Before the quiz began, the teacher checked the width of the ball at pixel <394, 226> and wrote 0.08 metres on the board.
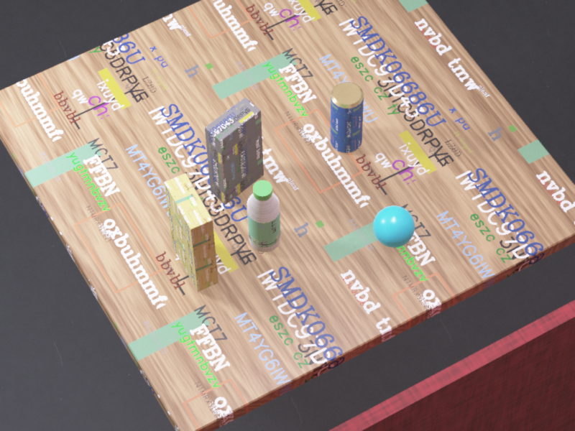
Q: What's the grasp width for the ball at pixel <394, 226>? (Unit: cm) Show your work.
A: Real span = 8.0 cm (as stated)
There's nothing to calculate: the width is 8.0 cm.
